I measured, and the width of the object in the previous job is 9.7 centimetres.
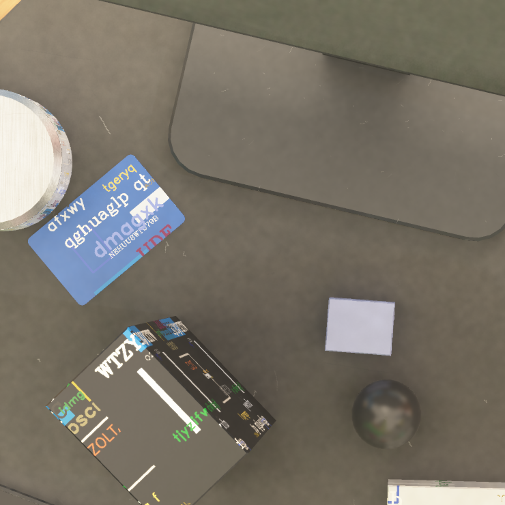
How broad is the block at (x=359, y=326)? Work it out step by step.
Depth: about 90.2 cm
Opposite edges: (326, 323), (392, 328)
Apparent size = sqrt((392 - 326)^2 + (328 - 323)^2) = 66 px
Focal length: about 1480 px
Real size = depth * apparent size / focal length = 90.2 * 66 / 1480 = 4.0 cm
